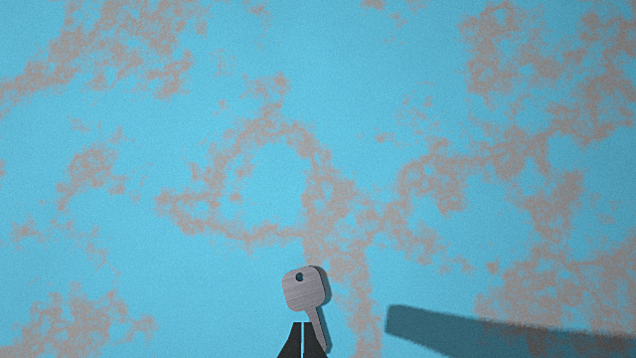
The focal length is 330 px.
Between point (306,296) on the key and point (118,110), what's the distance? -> 13.7 centimetres
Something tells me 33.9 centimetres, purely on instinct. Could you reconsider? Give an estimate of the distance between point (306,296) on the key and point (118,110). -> 13.7 centimetres
